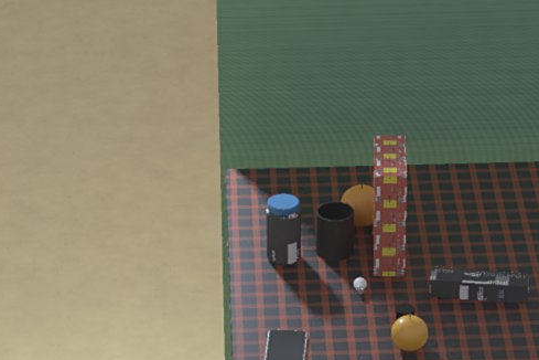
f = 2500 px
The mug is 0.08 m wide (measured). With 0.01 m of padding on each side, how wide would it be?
0.1 m

